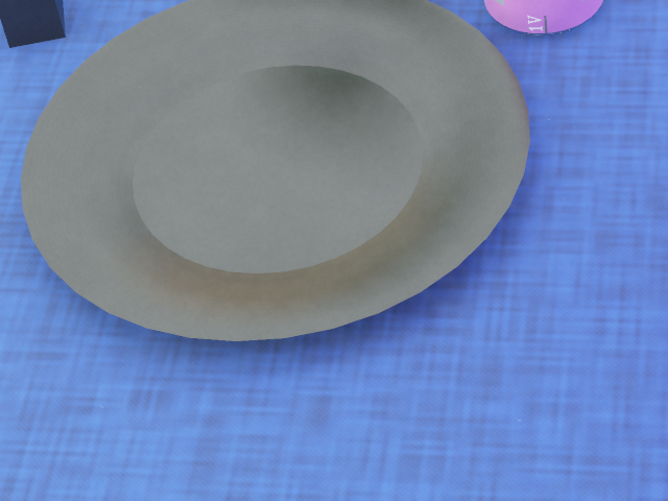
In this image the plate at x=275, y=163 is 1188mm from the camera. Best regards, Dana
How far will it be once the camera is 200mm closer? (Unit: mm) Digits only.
988
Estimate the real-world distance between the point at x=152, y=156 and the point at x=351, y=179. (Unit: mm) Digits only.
121
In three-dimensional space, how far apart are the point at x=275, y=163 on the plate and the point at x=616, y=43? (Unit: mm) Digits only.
217
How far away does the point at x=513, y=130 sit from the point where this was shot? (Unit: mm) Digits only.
1161
